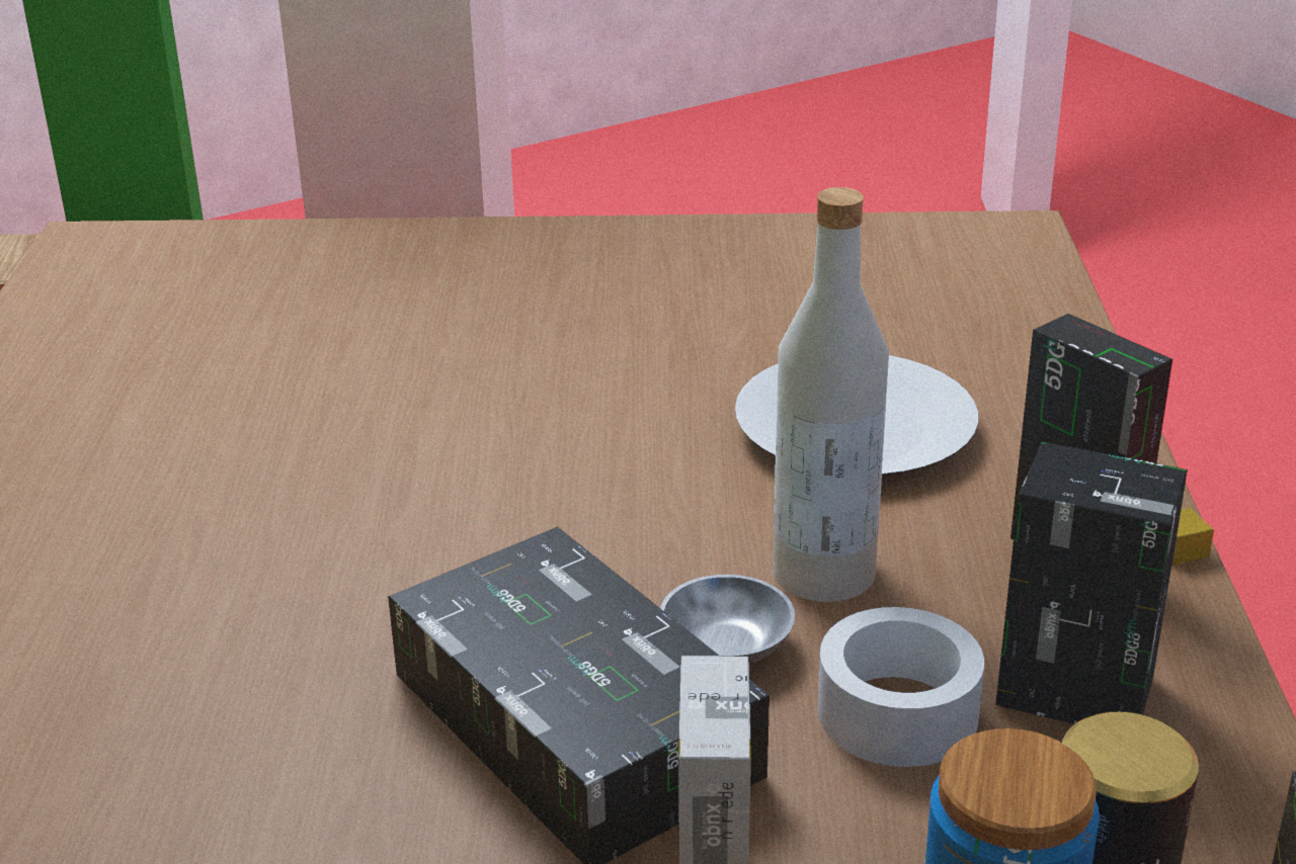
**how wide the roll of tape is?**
102 mm

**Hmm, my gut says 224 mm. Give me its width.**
102 mm

